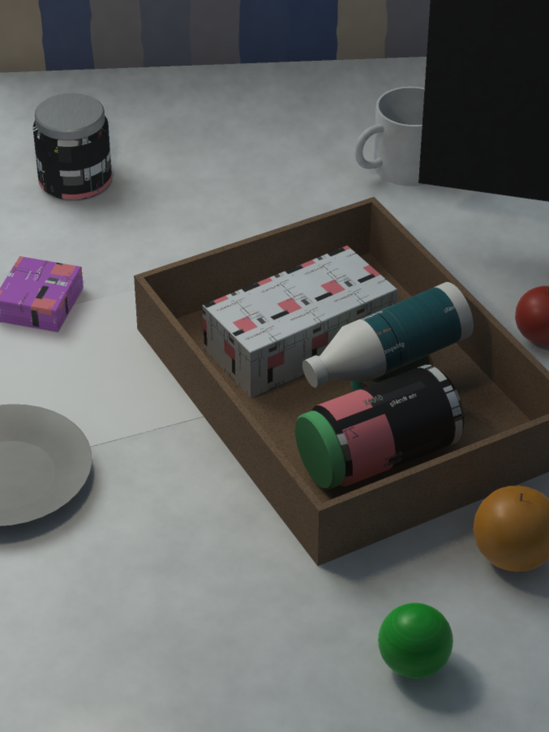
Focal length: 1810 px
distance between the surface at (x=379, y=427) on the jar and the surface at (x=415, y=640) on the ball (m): 0.25
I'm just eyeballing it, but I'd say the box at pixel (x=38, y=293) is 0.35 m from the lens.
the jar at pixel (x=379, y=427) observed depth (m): 1.76
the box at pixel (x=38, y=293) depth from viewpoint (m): 1.98
